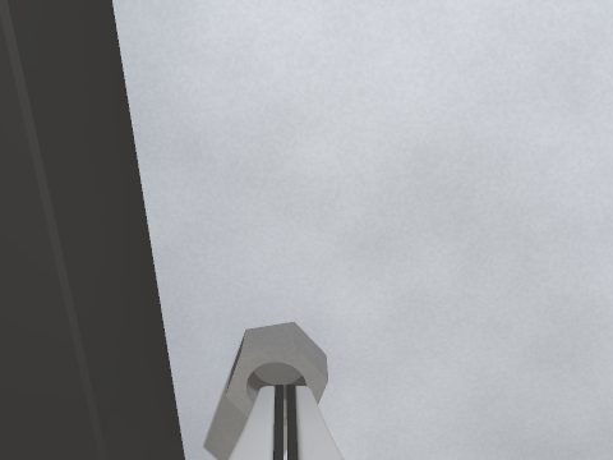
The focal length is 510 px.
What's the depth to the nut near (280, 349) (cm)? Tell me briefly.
Depth: 10.5 cm.
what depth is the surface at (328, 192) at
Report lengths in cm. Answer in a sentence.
It's roughly 10.5 cm from the lens.
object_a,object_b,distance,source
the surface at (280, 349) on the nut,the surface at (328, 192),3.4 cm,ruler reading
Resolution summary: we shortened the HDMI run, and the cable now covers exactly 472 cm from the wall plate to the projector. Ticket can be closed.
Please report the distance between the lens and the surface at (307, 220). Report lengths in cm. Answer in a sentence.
The depth is 10.8 cm.
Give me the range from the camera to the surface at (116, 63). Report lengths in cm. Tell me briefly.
9.4 cm from the camera.
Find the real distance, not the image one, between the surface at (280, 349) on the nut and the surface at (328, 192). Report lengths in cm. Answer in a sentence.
It's 3.4 cm.
